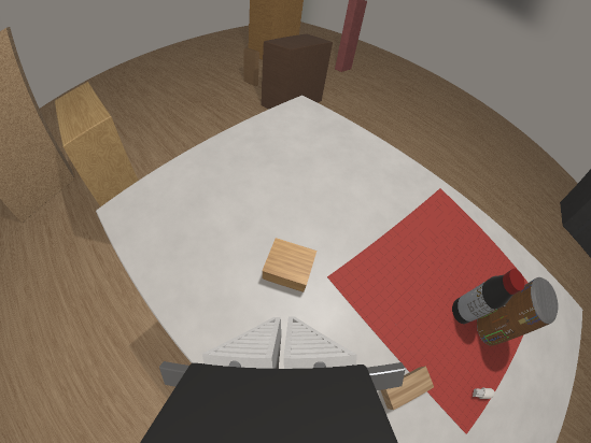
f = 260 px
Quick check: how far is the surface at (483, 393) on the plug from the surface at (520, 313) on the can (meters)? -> 0.126
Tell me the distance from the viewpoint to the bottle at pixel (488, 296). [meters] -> 0.25
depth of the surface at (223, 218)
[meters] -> 0.375
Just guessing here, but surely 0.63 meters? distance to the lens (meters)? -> 0.375
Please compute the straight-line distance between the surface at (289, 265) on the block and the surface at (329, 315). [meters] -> 0.083
